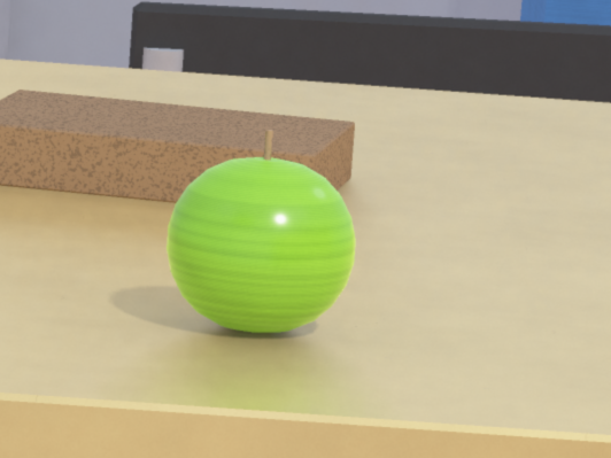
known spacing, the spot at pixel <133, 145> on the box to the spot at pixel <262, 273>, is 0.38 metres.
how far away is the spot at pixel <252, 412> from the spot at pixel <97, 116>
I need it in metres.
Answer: 0.58 metres
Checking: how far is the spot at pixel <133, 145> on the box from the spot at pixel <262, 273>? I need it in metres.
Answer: 0.38 metres
